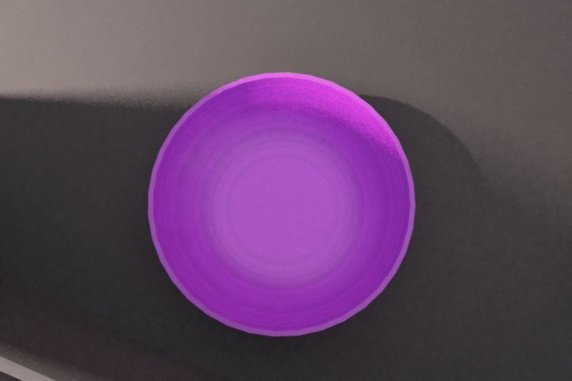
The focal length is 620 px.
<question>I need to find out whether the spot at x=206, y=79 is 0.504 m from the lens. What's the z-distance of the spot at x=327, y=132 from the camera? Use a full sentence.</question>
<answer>The depth at the spot at x=327, y=132 is 0.408 m.</answer>
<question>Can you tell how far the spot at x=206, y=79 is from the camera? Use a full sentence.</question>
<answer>The camera is separated from the spot at x=206, y=79 by 0.43 m.</answer>
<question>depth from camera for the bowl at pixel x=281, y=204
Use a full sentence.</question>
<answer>Along the camera's viewing axis, the bowl at pixel x=281, y=204 is 0.41 m out.</answer>
